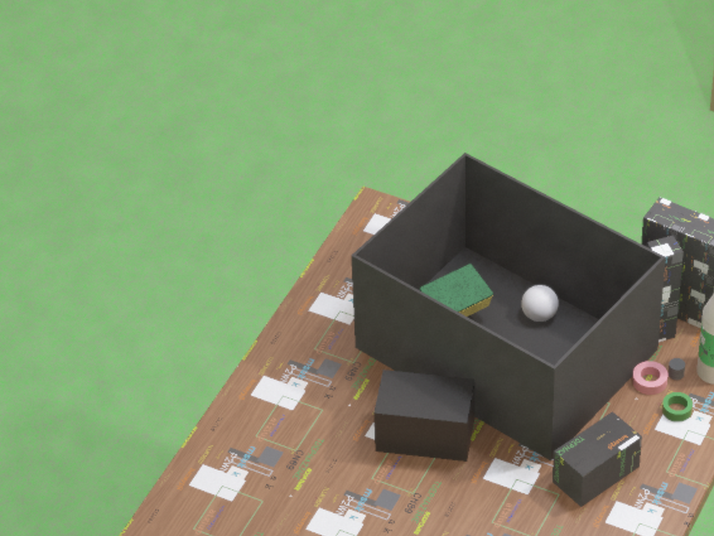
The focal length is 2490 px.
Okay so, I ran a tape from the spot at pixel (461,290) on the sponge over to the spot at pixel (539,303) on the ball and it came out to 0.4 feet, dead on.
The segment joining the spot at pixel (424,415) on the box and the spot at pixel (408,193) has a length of 5.4 feet.
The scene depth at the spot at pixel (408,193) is 17.1 feet.
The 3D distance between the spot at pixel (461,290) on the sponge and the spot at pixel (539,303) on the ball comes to 0.4 feet.
